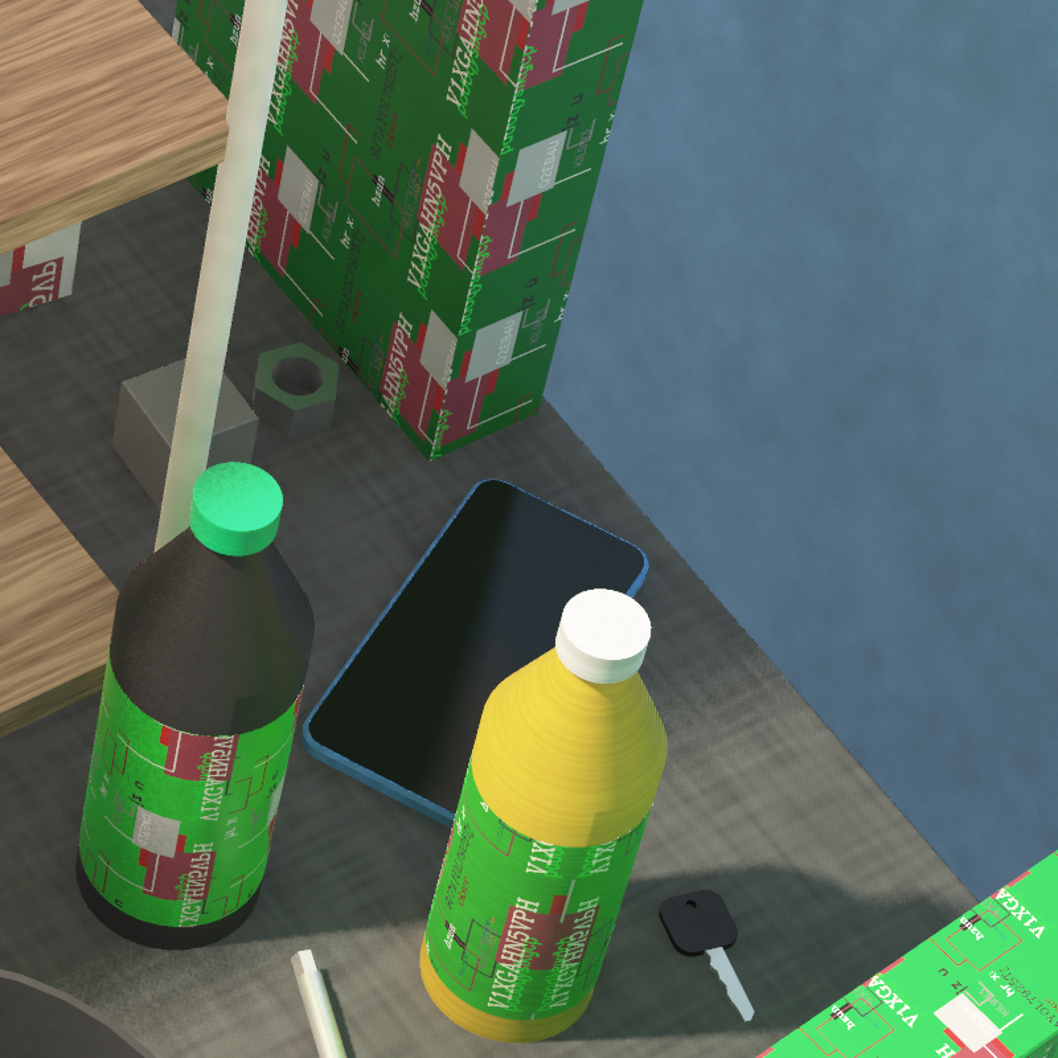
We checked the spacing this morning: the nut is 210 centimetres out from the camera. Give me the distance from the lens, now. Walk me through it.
Depth ≈ 210.0 cm (given)
There's nothing to calculate: the depth is 210.0 cm.
